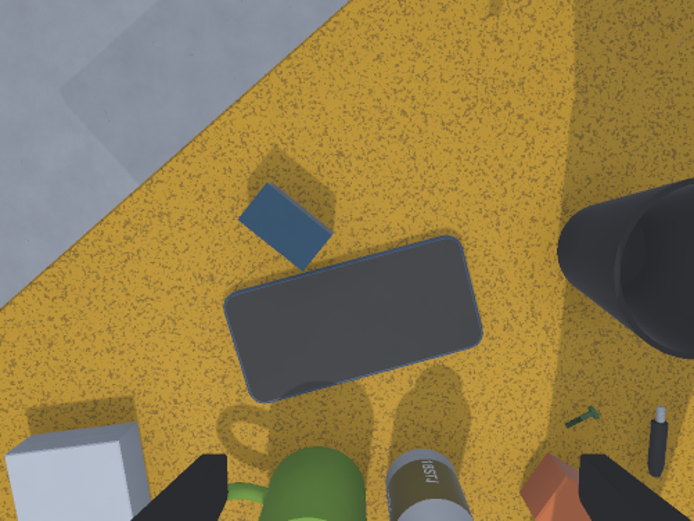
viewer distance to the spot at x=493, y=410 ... 36.2 centimetres
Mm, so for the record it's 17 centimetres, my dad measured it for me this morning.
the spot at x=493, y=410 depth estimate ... 17 centimetres
